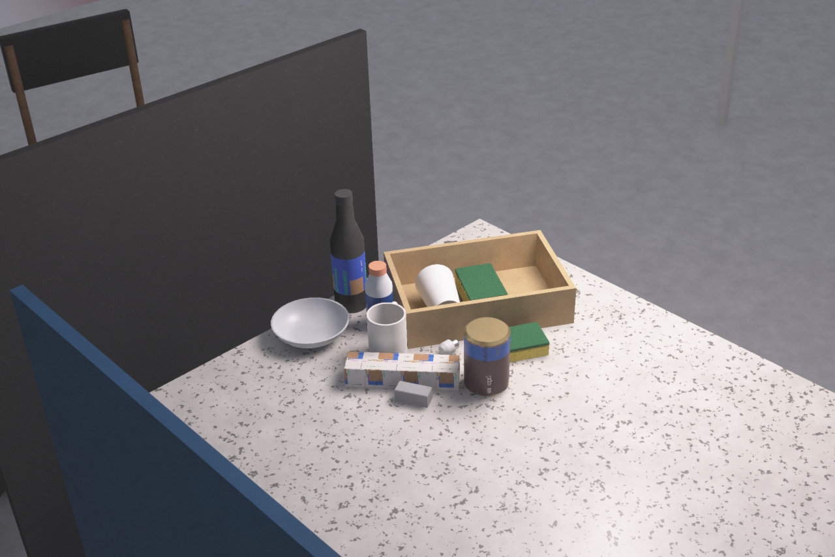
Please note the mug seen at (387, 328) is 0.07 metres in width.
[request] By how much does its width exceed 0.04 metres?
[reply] 0.03 metres
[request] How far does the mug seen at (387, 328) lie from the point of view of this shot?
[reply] ~1.94 metres
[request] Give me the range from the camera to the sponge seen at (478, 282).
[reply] ~2.14 metres
